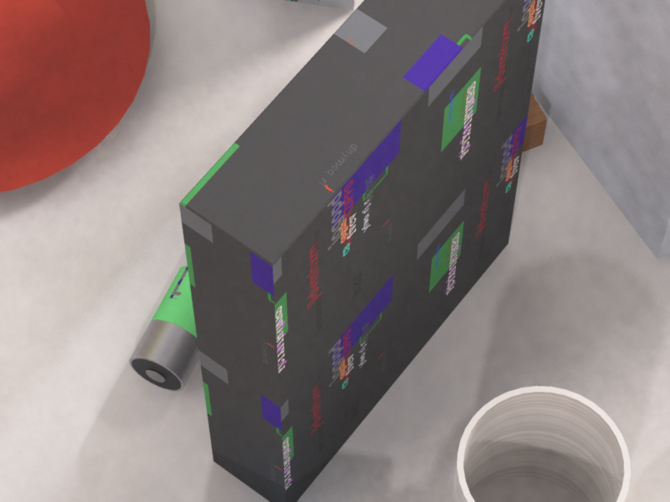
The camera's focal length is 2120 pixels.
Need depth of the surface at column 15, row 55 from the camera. 1.247 meters
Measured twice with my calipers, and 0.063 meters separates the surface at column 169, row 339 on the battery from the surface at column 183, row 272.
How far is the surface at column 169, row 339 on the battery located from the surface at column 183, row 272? 0.063 meters
